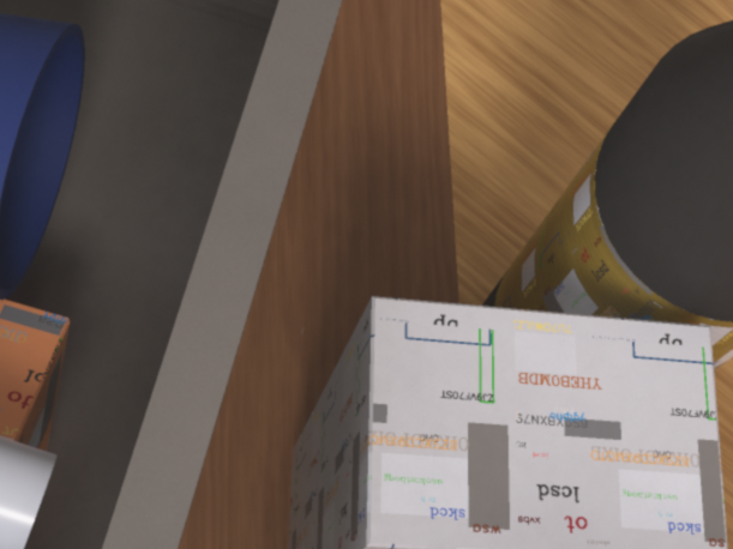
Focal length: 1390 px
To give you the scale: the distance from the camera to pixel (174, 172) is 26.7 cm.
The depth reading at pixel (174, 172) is 26.7 cm.
